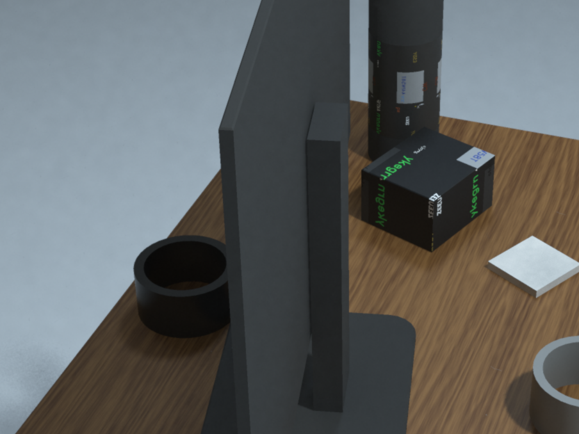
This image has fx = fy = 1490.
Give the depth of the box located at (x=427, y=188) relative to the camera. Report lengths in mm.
roughly 1439 mm
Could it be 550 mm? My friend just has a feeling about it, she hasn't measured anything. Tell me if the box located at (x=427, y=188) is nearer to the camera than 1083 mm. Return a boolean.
false
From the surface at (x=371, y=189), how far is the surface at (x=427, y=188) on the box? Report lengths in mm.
roughly 63 mm
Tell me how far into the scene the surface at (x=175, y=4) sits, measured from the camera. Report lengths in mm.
roughly 3880 mm
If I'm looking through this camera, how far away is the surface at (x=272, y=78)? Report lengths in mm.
roughly 922 mm
